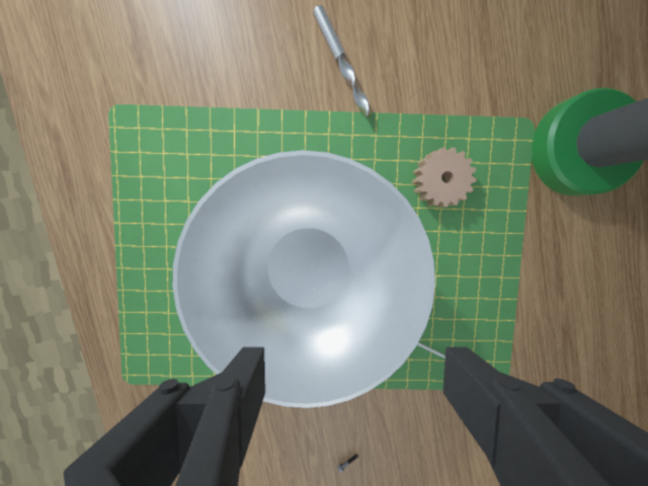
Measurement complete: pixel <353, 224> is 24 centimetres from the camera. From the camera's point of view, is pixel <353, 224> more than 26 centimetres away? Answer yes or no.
no
